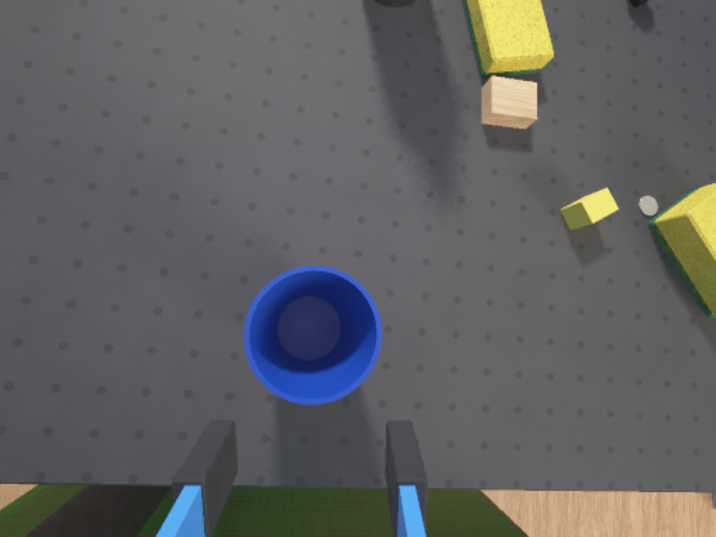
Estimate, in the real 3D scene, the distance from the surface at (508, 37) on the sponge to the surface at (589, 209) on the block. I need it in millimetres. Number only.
164
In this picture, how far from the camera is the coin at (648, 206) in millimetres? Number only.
358
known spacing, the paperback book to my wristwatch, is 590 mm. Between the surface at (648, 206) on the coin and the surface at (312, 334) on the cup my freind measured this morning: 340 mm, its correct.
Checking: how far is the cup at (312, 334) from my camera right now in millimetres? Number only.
294
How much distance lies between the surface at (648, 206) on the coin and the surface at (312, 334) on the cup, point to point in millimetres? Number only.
340
